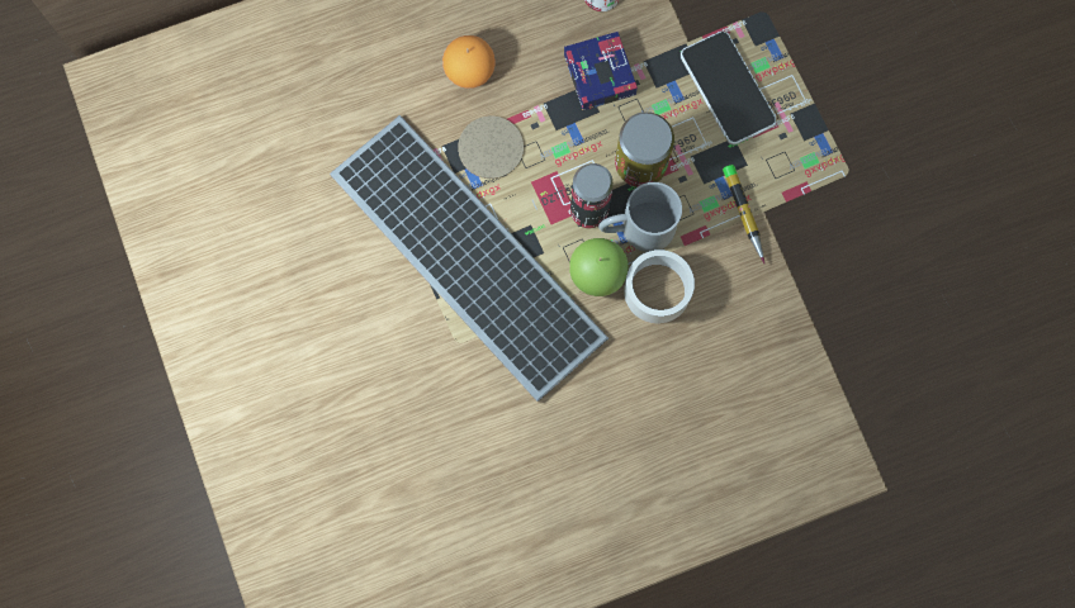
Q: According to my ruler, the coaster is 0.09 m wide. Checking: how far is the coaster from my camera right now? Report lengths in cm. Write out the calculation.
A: Actual size = 9.0 cm (from the question)
Endpoints: (458, 147), (522, 147)
Size in the image = 522 - 458 = 64 px
Focal length ≈ 1410 px
Distance from the camera = focal length · actual size / size in the image = 1410 · 9.0 / 64 = 198.3 cm
